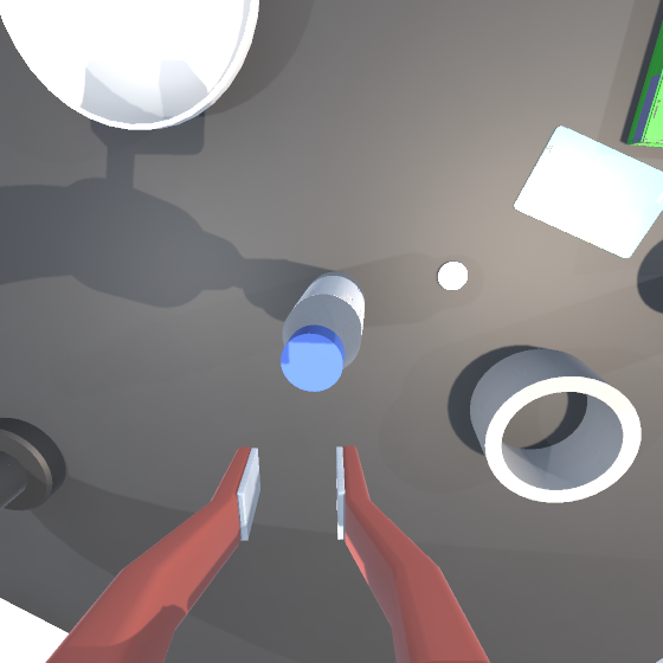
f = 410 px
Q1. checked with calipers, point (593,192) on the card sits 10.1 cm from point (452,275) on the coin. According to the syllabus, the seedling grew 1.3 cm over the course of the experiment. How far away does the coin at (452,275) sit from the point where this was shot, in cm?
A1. 28.9

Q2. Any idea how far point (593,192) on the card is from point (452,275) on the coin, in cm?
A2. 10.1

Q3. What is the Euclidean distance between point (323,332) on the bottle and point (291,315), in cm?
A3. 3.4

